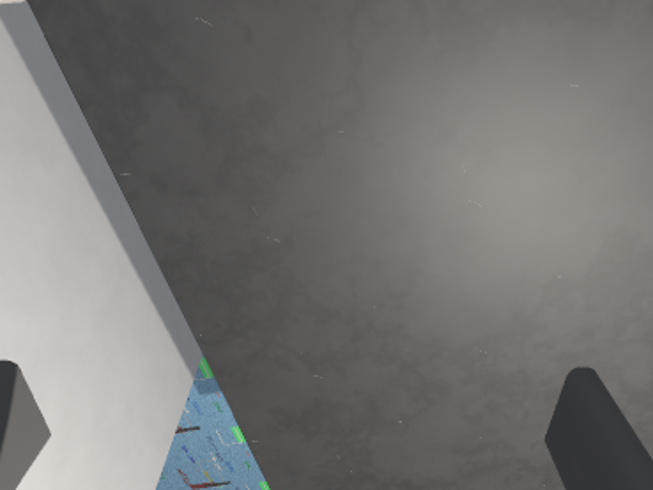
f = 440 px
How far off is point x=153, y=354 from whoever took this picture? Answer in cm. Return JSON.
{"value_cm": 106.7}

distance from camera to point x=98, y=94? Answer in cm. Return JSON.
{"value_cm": 36}

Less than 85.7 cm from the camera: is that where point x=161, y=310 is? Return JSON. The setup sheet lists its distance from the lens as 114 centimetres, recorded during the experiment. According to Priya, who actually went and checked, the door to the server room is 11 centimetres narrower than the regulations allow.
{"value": false}

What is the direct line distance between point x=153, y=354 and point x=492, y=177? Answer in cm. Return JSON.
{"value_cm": 93.1}

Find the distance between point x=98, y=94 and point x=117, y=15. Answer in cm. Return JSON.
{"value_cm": 6.4}

